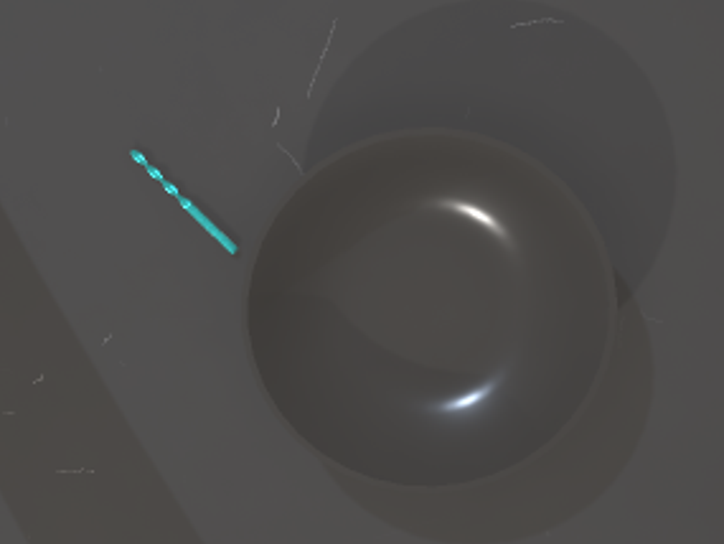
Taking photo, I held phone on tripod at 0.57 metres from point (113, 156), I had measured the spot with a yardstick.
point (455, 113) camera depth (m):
0.556
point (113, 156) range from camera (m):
0.57
